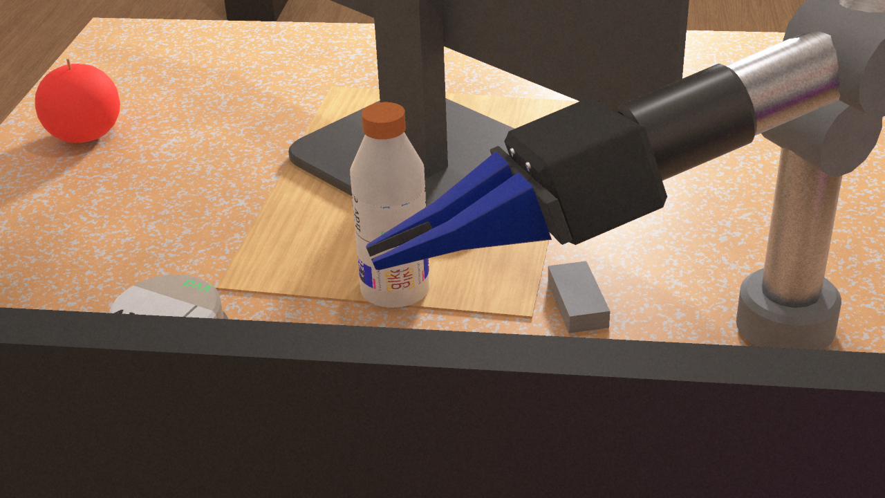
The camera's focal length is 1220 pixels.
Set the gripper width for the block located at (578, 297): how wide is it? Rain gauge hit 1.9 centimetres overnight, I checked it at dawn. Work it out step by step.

Distance ≈ 89.1 cm
Edges: (557, 305), (599, 288)
Size in pixels = √((599 - 557)² + (305 - 288)²) = 45 px
Physical size = distance · size in pixels / focal length = 89.1 · 45 / 1220 = 3.3 cm
